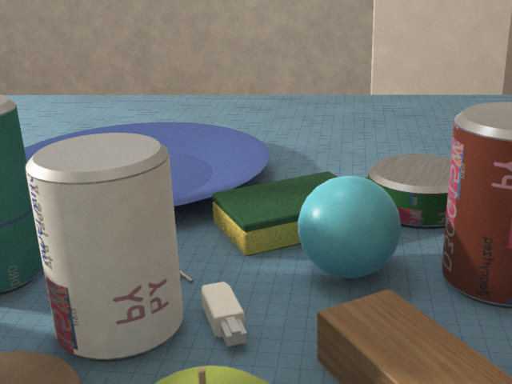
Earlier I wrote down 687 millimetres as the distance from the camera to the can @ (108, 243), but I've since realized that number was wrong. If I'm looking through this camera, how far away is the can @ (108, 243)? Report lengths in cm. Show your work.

Actual size ≈ 7.1 cm
Edges: (41, 259), (175, 234)
Size in the image = sqrt((175 - 41)^2 + (259 - 234)^2) = 136 px
Focal length ≈ 630 px
Depth = focal length * actual size / size in the image = 630 * 7.1 / 136 = 32.9 cm
